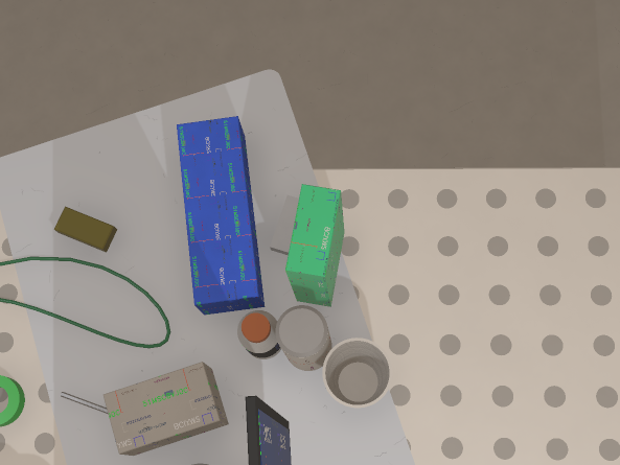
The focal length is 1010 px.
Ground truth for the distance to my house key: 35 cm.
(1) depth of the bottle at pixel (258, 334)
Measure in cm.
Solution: 105.4
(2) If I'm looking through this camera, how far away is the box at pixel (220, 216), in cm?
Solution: 111.3
